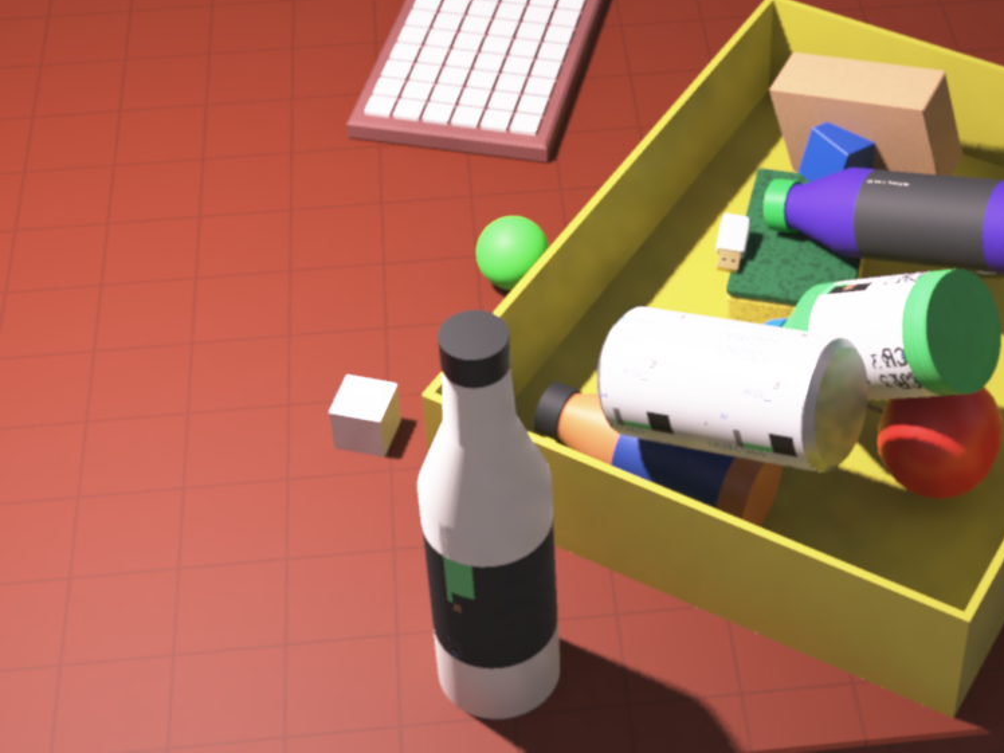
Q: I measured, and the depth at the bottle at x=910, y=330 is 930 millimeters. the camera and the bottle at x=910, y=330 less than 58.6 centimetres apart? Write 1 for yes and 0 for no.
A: 0
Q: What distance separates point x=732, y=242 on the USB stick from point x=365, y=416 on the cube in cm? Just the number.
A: 20.9
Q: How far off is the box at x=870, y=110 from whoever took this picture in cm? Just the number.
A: 109.3
